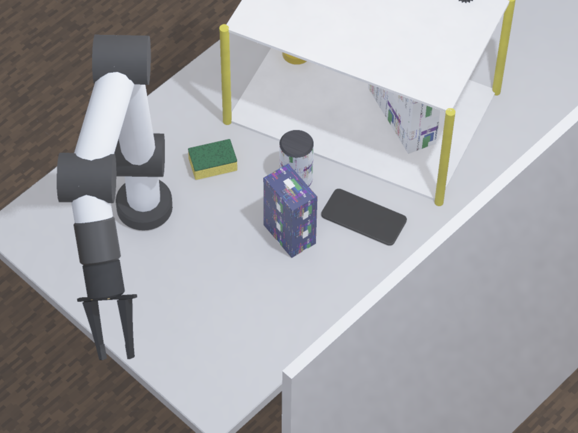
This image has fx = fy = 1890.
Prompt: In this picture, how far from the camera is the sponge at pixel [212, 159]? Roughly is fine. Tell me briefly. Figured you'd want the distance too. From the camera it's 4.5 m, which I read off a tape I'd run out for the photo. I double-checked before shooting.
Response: From what you told me, 4.5 m.

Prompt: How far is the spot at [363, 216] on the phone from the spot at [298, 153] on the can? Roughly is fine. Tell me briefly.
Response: Straight line: 0.2 m.

